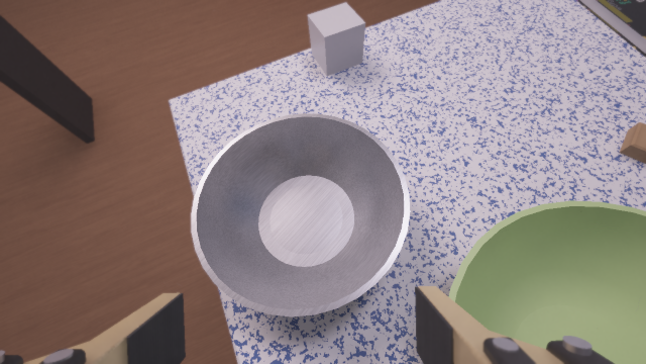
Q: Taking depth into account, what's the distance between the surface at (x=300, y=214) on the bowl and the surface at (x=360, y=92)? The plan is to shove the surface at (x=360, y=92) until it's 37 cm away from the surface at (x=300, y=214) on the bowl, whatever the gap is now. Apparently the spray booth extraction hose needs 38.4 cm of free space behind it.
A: 12.9 cm
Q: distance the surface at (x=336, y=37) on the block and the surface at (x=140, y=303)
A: 89.2 cm
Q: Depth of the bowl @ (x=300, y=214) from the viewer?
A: 18.7 cm
